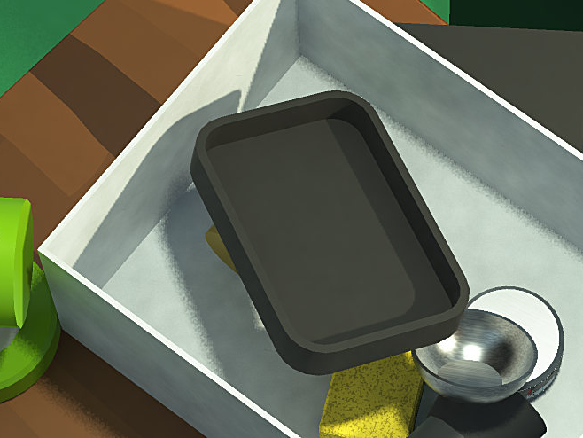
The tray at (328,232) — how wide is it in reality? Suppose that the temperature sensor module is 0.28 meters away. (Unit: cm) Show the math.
Depth ≈ 221.8 cm
Endpoints: (238, 274), (416, 187)
Size in pixels = √((416 − 238)² + (274 − 187)²) = 198 px
Focal length ≈ 3020 px
Actual size = depth × size in pixels / focal length = 221.8 × 198 / 3020 = 14.5 cm
